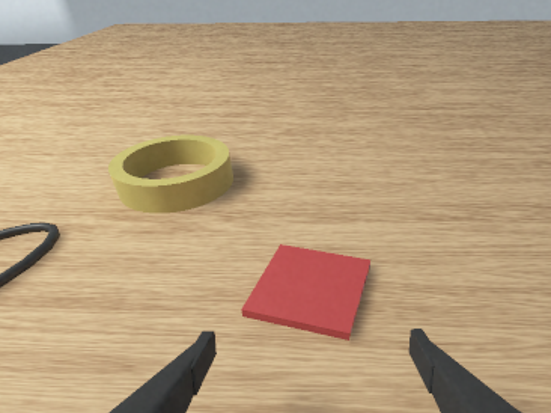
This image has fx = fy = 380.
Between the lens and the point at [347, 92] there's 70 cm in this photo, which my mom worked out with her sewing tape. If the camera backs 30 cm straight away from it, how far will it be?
100 cm
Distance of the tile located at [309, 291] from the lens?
27.2 cm
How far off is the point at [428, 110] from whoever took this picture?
60 cm
